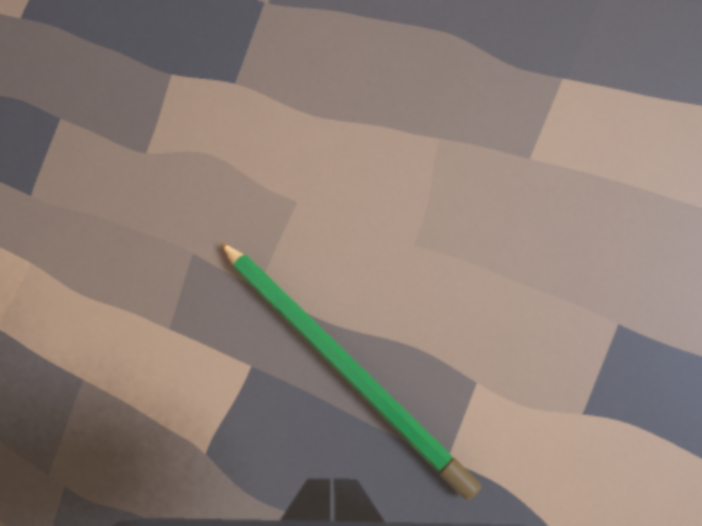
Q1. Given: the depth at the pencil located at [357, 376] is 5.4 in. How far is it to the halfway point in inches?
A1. 2.7 in

